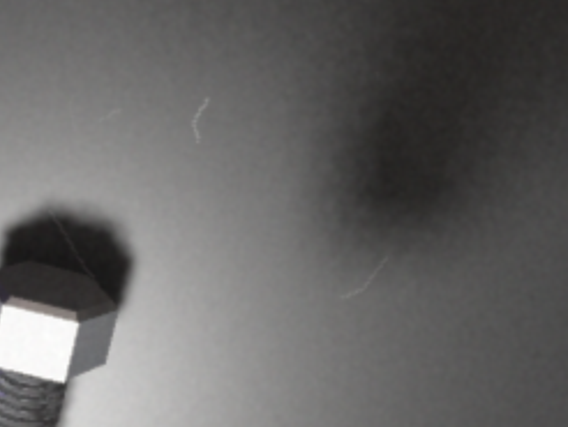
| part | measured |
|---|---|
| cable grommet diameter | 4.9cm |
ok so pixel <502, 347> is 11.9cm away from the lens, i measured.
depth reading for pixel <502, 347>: 11.9cm
